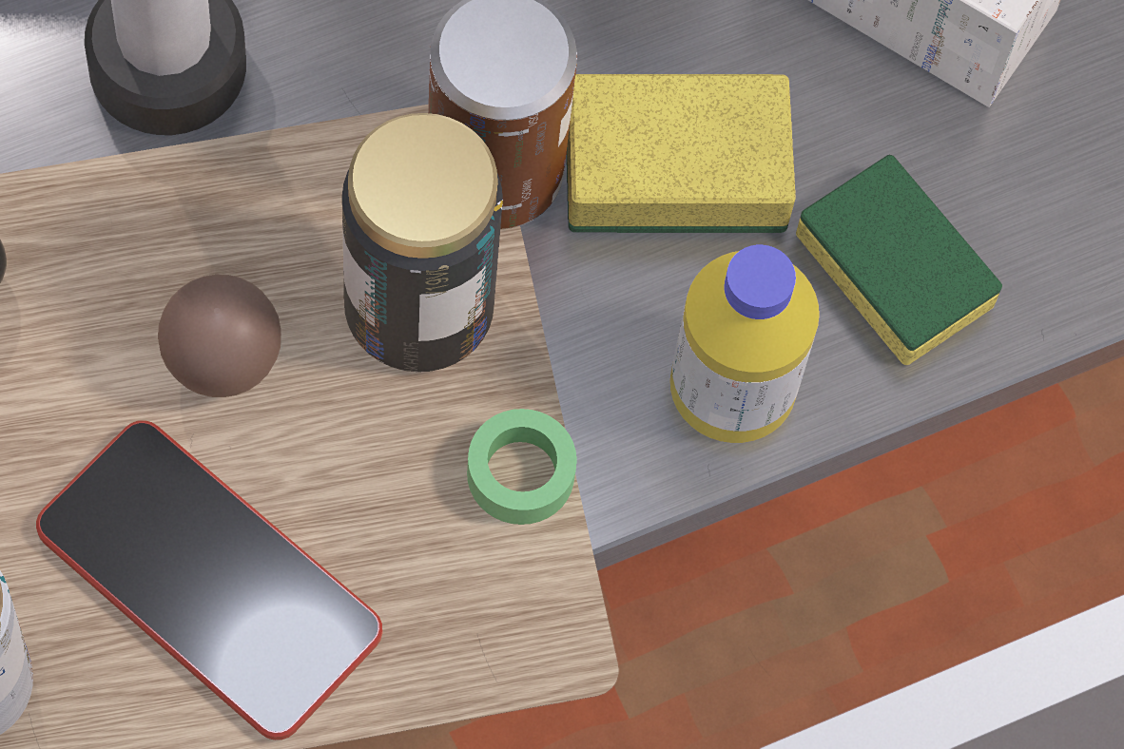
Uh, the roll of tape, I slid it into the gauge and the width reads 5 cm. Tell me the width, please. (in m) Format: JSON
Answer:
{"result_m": 0.05}
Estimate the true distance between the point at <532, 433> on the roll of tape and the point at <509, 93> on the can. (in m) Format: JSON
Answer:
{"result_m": 0.17}
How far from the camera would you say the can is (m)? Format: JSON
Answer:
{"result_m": 1.5}
